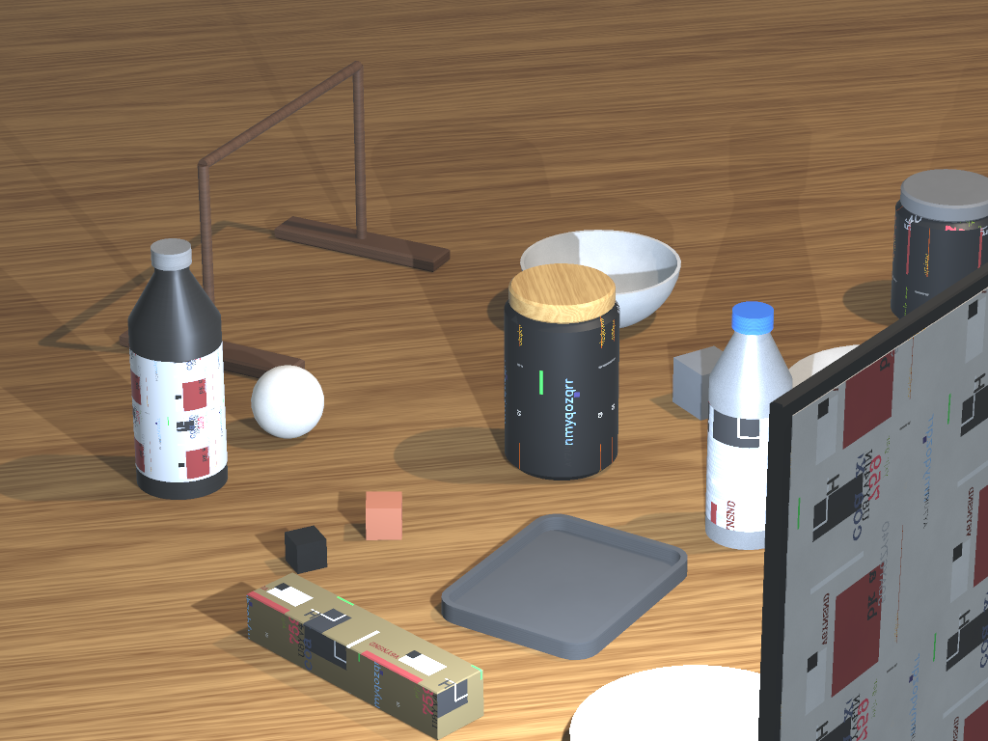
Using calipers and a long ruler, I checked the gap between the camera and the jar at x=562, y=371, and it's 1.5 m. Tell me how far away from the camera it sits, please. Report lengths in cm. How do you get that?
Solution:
Depth ≈ 150.0 cm, as given
Answer: 150.0 cm
